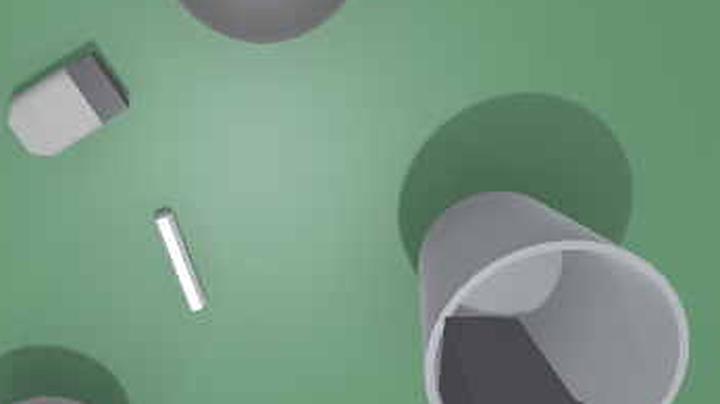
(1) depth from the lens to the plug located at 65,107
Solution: Around 30.7 cm
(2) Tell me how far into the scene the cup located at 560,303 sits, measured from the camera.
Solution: Around 36.2 cm
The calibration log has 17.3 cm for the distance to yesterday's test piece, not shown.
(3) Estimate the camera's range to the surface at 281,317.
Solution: Around 36.2 cm
